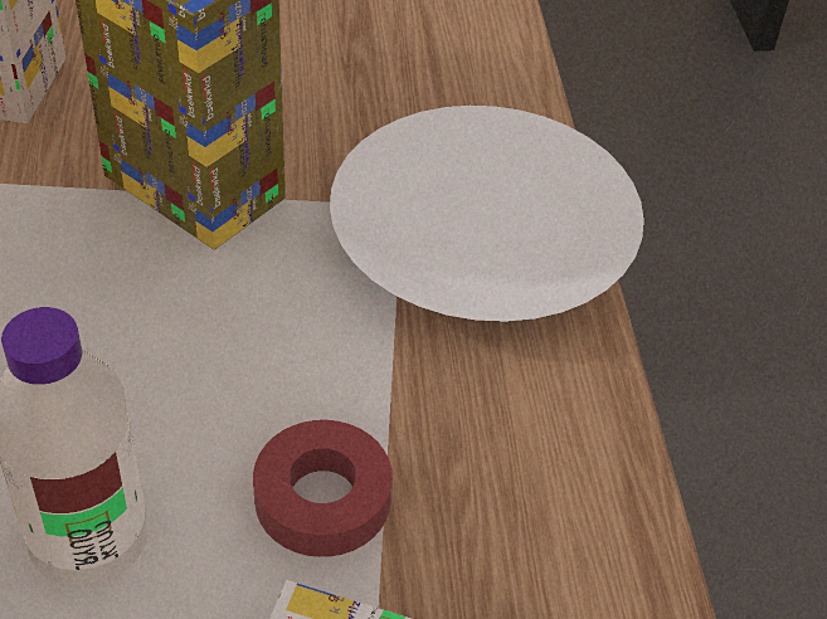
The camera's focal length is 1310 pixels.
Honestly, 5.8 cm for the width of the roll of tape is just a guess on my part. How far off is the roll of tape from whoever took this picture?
approximately 61.5 cm
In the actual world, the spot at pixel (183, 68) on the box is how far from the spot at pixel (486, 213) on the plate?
approximately 20.9 cm
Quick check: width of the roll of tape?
approximately 6.5 cm
